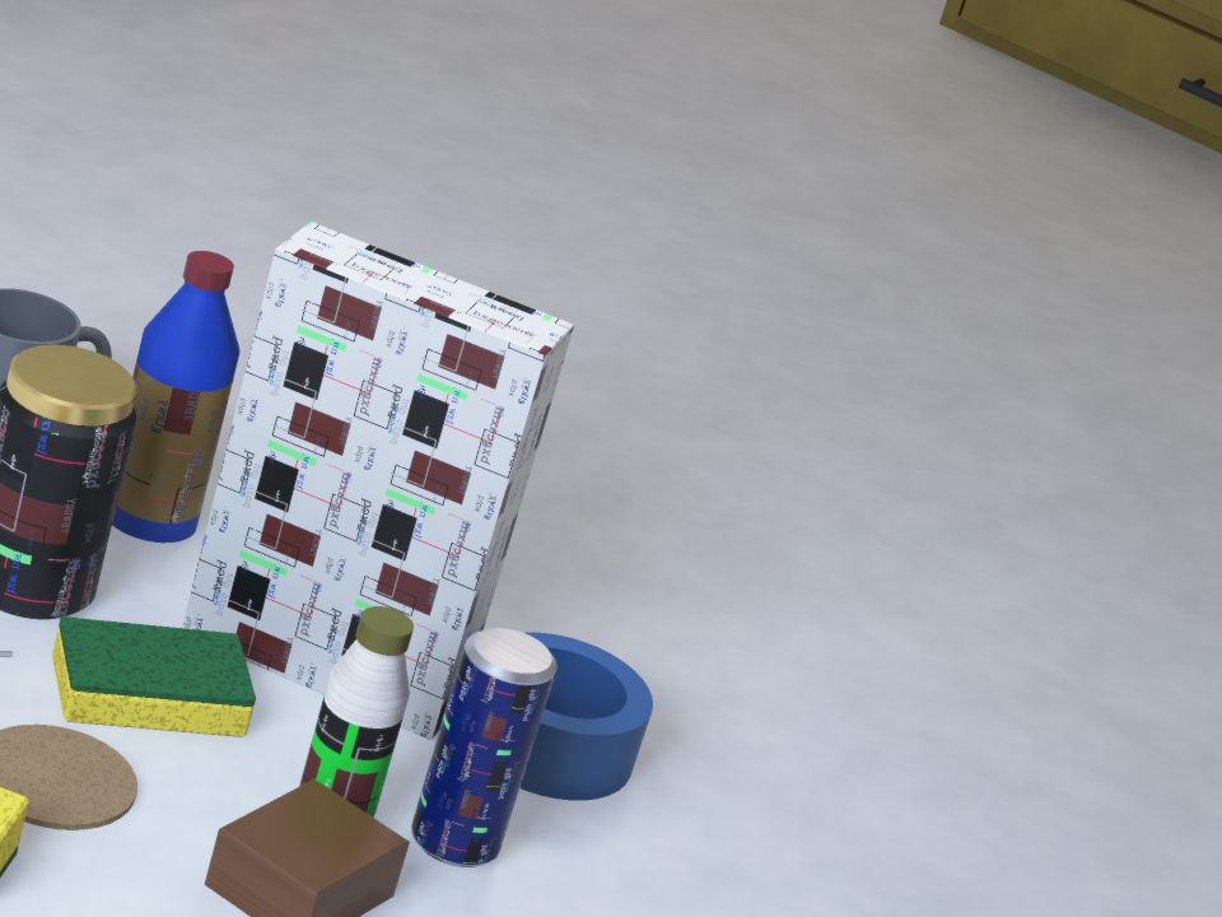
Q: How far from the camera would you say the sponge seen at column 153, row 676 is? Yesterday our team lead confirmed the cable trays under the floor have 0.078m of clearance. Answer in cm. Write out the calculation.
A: Actual size ≈ 11.6 cm
Endpoints: (55, 668), (252, 687)
Size in pixels = sqrt((252 - 55)^2 + (687 - 668)^2) = 198 px
Focal length ≈ 3130 px
Depth = focal length * actual size / size in pixels = 3130 * 11.6 / 198 = 183.4 cm
